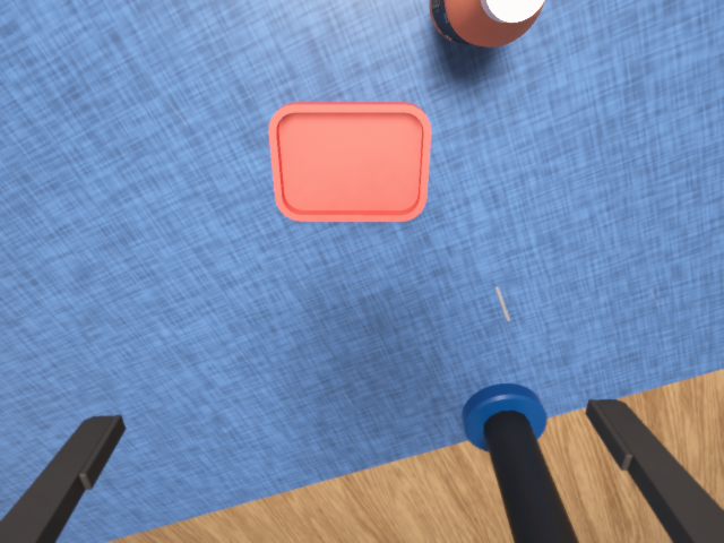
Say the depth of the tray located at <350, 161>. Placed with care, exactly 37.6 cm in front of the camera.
37.6 cm

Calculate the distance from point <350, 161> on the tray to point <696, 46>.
27.2 cm

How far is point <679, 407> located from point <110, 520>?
148.6 cm

